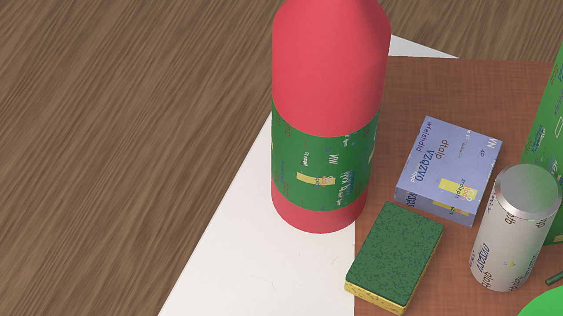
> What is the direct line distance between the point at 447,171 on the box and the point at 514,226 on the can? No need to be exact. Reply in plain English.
Approximately 6 in.
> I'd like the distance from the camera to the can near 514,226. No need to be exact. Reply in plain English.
About 34 in from the camera.
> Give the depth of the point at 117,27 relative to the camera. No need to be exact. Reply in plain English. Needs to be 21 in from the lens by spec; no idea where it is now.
Roughly 83 in.
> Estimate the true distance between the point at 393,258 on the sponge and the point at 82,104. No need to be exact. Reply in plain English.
It comes to 46 in.
